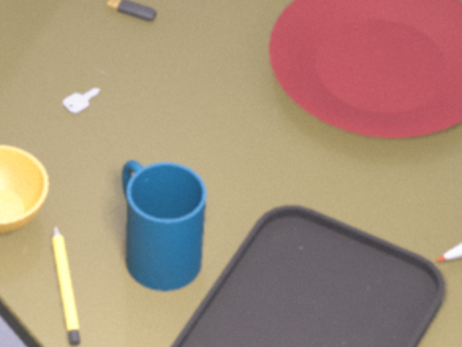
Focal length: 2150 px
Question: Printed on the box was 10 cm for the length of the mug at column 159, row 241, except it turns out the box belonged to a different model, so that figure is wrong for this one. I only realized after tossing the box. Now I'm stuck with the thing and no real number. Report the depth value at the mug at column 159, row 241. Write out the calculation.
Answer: Real size ≈ 11.5 cm
Edge pixels: (163, 163), (163, 290)
Apparent size = 290 - 163 = 127 px
Distance = focal length × real size / apparent size = 2150 × 11.5 / 127 = 194.7 cm
